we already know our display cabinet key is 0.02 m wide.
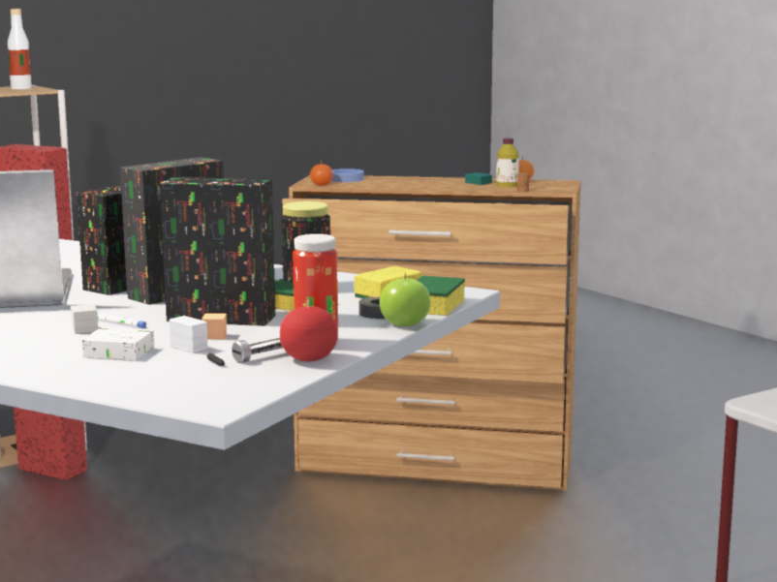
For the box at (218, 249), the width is 0.17 m.
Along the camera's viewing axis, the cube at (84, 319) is 1.97 m out.
